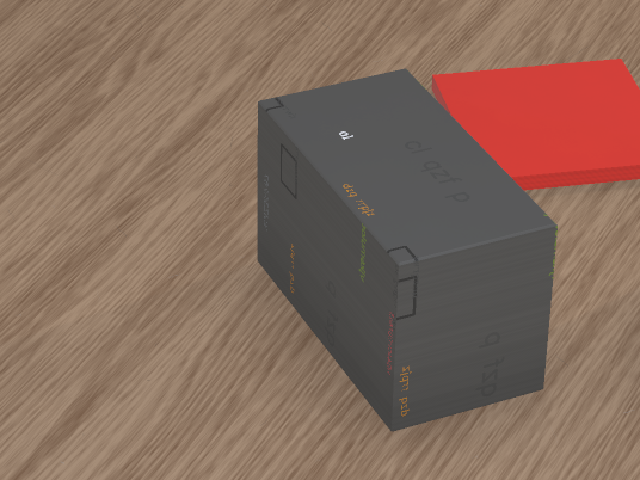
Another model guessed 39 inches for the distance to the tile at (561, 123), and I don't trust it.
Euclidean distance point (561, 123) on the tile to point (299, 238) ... 7.1 inches
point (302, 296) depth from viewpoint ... 39.3 inches
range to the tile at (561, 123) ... 44 inches
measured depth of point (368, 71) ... 45.9 inches
